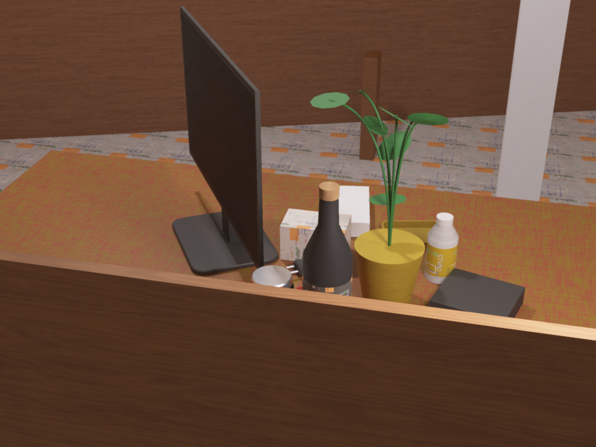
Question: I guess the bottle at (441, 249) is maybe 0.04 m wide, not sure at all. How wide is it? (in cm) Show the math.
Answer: Distance ≈ 152.7 cm
Endpoints: (426, 246), (457, 249)
Size in the image = √((457 − 426)² + (249 − 246)²) = 31 px
Focal length ≈ 850 px
Real size = distance × size in the image / focal length = 152.7 × 31 / 850 = 5.6 cm
